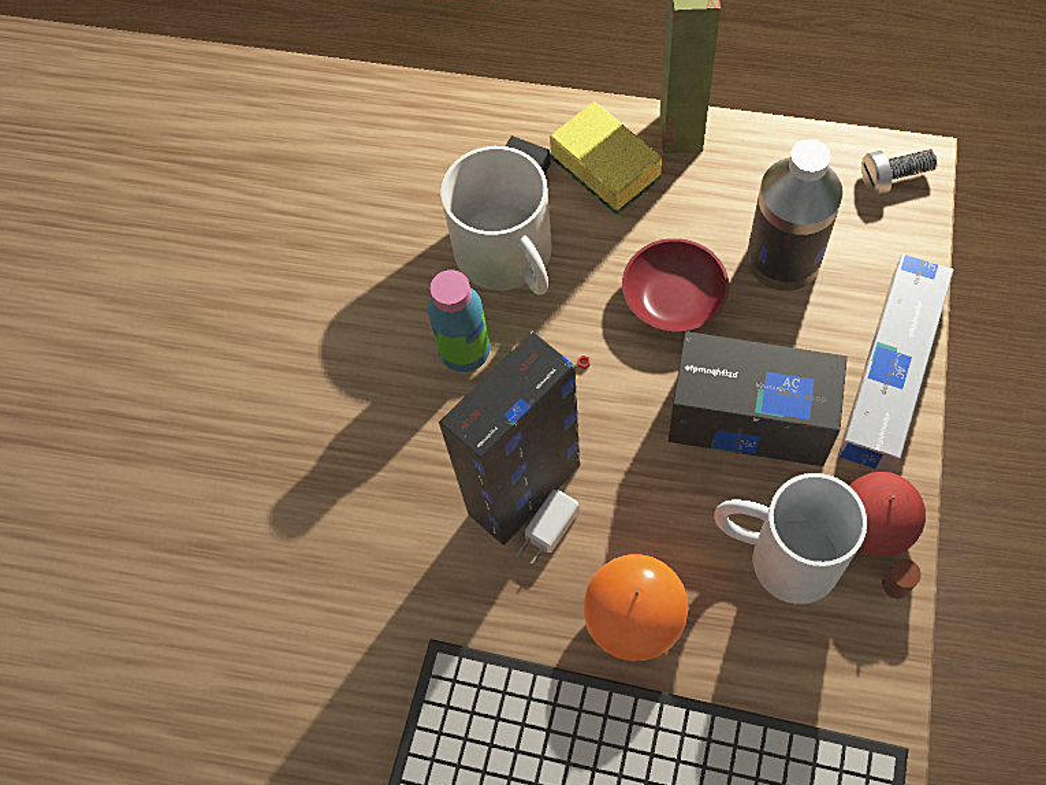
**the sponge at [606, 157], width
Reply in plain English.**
I'd put it at 6.4 cm.

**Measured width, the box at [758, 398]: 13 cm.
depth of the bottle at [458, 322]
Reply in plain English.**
That's 94.3 cm.

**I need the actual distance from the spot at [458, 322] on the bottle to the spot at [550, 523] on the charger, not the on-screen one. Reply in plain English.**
It comes to 17.6 cm.

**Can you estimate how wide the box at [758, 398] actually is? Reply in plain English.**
The stated value is 13 cm.

